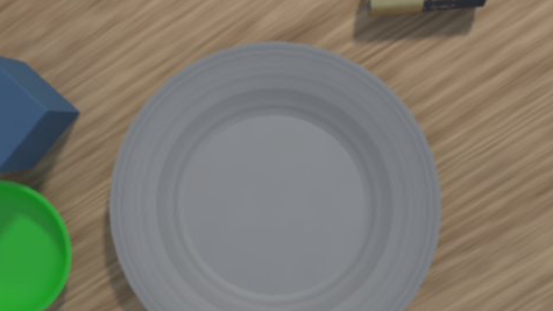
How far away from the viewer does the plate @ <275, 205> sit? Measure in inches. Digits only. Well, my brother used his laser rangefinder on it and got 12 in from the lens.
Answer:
12
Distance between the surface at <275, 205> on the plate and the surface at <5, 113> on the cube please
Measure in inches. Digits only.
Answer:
5.6
